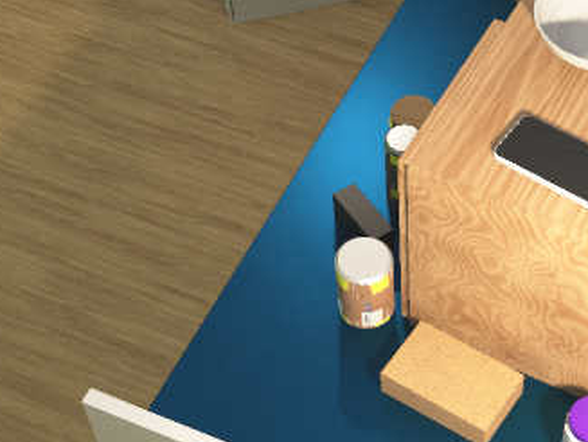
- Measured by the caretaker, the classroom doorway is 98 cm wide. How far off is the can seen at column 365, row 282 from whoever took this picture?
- ~177 cm
